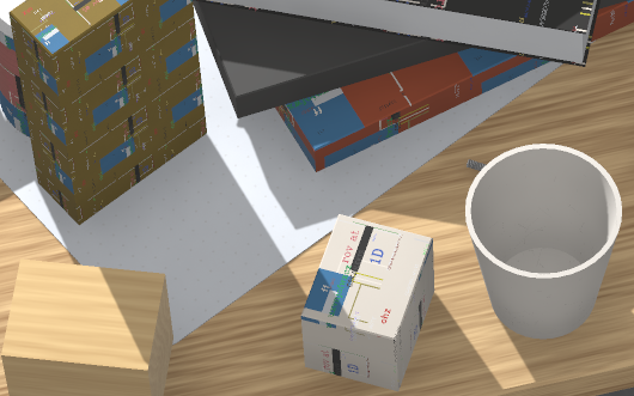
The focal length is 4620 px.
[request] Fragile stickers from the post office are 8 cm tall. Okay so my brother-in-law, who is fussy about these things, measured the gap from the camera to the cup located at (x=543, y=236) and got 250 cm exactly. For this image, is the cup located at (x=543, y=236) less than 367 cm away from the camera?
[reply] yes
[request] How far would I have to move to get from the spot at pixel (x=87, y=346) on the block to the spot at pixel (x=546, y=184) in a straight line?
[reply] 26 cm
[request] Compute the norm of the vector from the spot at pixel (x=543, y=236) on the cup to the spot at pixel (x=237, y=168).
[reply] 18 cm
